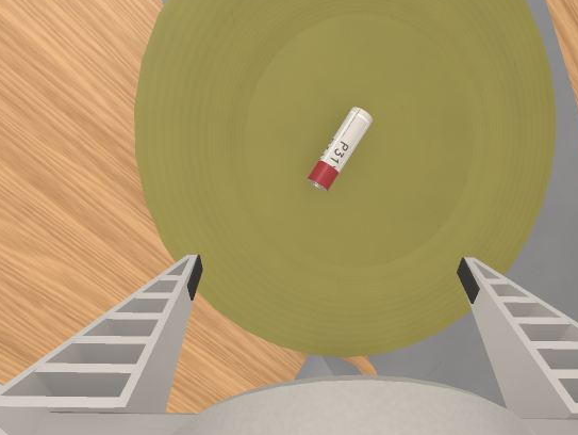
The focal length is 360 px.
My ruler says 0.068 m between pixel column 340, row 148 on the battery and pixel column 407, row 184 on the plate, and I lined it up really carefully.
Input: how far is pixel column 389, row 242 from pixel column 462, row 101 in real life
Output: 0.121 m
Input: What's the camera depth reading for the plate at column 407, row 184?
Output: 0.271 m
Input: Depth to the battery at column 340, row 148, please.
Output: 0.239 m
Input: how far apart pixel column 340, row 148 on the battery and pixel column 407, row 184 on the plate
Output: 0.068 m
